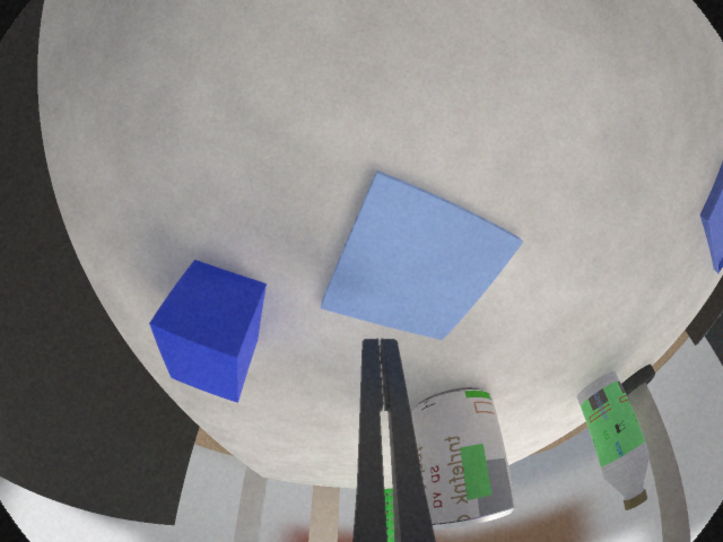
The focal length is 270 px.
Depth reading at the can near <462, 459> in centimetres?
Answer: 14.2
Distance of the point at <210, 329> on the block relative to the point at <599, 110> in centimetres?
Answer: 18.8
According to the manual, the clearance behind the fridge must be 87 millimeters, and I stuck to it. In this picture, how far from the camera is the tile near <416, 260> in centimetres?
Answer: 11.1
